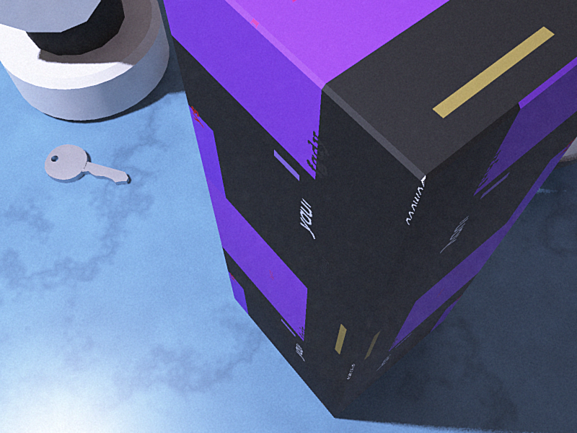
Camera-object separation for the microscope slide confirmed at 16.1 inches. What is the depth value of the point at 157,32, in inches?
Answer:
13.2
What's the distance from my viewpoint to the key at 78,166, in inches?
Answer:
12.9
